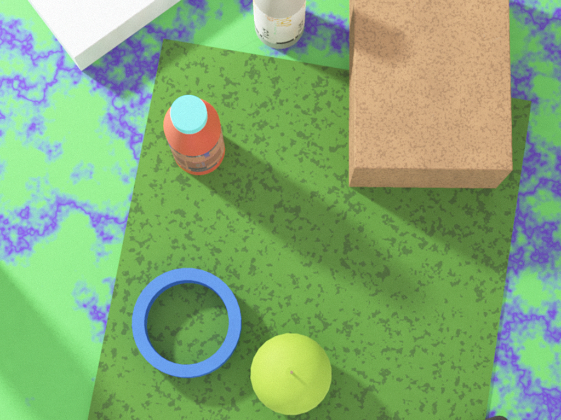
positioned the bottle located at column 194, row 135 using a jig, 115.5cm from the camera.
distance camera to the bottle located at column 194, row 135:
115.5cm
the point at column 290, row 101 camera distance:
129.8cm
